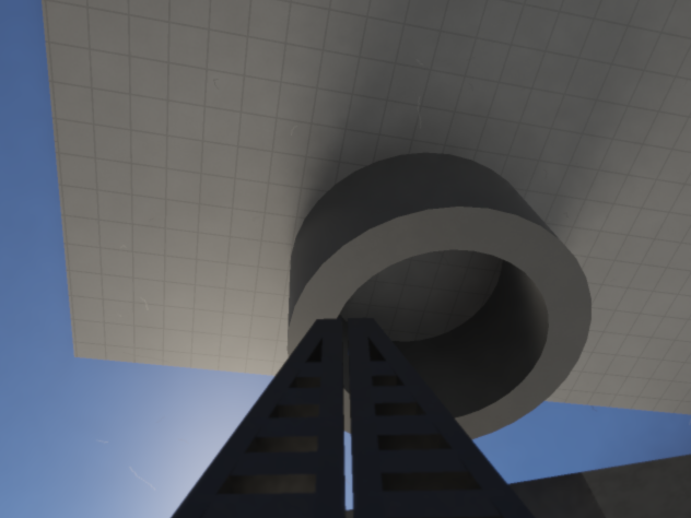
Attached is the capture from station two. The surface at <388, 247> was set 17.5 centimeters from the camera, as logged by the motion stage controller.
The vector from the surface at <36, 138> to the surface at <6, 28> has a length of 3.9 centimeters.
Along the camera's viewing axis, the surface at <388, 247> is 17.5 centimeters out.
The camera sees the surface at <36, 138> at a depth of 20.1 centimeters.
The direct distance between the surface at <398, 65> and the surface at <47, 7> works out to 12.4 centimeters.
